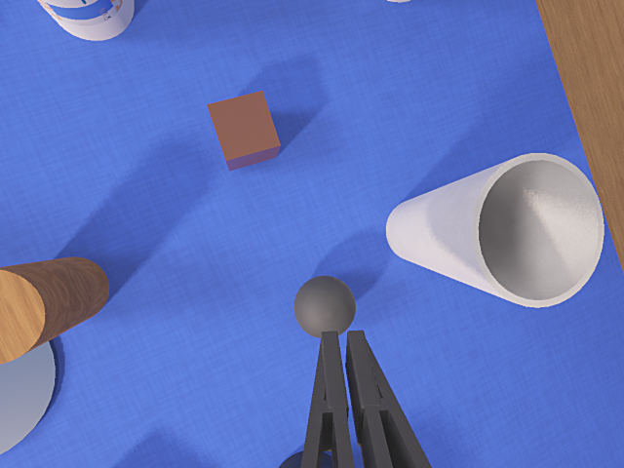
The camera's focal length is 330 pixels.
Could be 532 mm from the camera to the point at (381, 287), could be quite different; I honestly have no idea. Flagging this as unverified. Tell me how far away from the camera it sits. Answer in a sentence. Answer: The camera is separated from the point at (381, 287) by 240 mm.
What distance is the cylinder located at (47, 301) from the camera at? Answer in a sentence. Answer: The cylinder located at (47, 301) is at a depth of 144 mm.
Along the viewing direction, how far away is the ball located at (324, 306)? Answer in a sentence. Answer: In camera coordinates, the ball located at (324, 306) has a depth of 192 mm.
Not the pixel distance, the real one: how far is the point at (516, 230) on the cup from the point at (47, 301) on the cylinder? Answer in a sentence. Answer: The segment joining the point at (516, 230) on the cup and the point at (47, 301) on the cylinder has a length of 235 mm.
